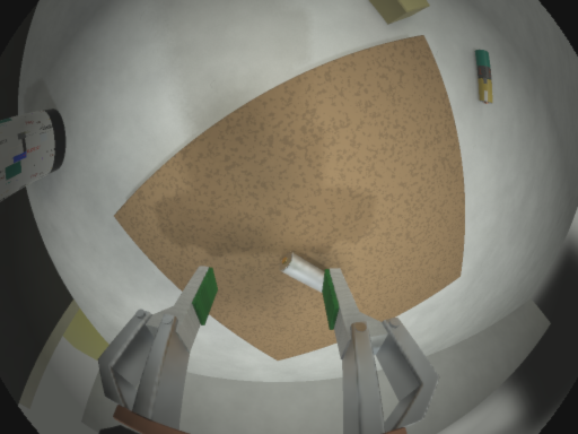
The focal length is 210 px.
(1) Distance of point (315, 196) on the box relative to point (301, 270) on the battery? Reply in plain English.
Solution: That's roughly 1.9 in.
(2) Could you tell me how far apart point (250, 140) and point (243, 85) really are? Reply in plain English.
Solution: I'd say 1.7 in.
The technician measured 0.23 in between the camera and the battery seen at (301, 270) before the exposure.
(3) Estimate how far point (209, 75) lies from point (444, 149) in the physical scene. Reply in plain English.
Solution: approx 6.4 in
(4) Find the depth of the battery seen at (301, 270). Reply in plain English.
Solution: It looks closer to 5 in, so I'd double-check that 0.23 in.
